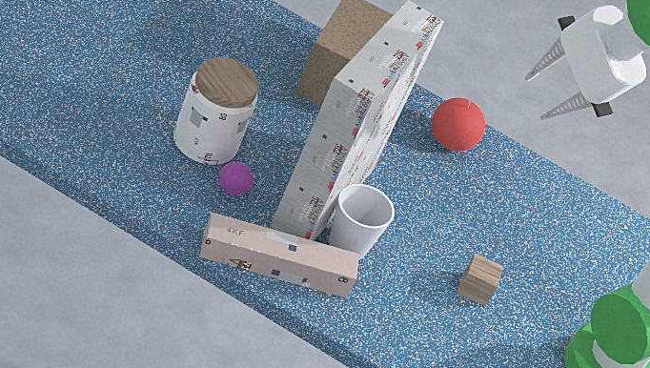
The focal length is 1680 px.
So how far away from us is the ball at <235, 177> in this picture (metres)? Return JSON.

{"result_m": 2.14}

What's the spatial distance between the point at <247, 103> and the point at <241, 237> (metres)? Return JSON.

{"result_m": 0.18}

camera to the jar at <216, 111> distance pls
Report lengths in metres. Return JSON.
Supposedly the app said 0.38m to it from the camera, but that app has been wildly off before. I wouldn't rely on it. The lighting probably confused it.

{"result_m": 2.12}

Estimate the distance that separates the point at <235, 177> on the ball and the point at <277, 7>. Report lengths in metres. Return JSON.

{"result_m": 0.41}

